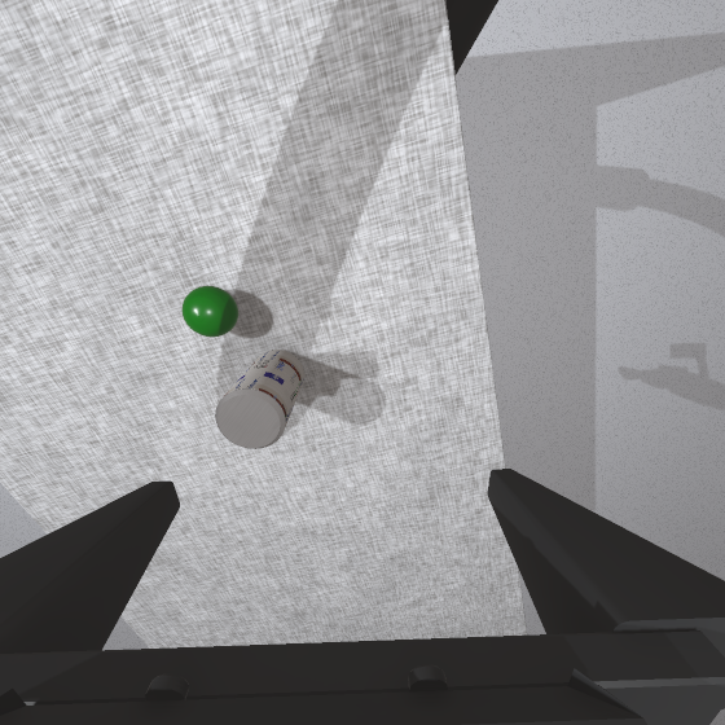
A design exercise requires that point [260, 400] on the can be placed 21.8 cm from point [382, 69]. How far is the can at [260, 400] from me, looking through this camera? 27.6 cm
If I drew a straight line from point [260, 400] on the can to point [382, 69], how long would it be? 33.4 cm
